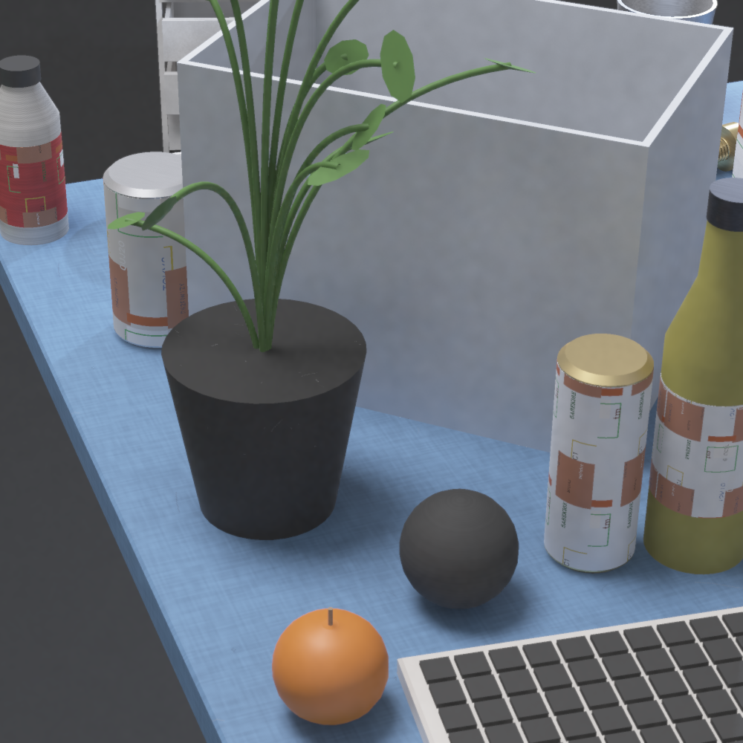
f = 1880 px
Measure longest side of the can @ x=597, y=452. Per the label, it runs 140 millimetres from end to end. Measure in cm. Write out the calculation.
True size ~ 14.0 cm (your figure)
Answer: 14.0 cm
